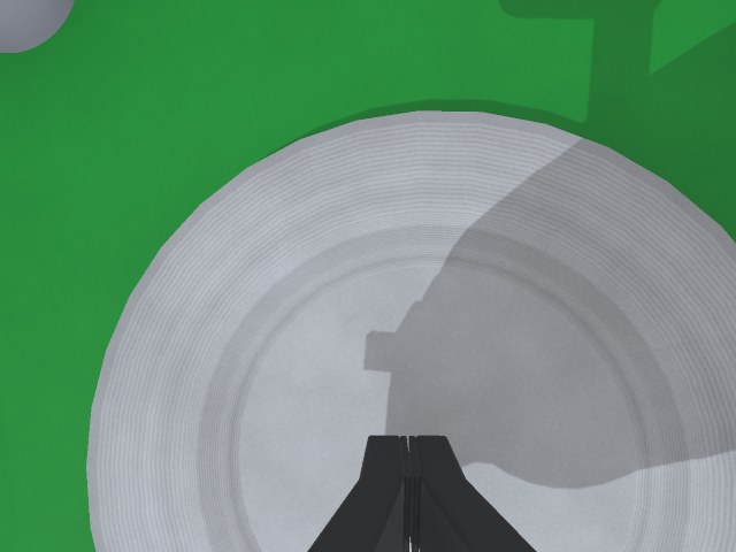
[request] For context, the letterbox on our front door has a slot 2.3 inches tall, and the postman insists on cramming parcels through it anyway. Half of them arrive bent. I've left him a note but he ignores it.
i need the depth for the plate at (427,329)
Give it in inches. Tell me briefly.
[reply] Somewhere near 6.2 inches.
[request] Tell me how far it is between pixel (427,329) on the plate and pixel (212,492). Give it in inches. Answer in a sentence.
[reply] I get 3.4 inches.
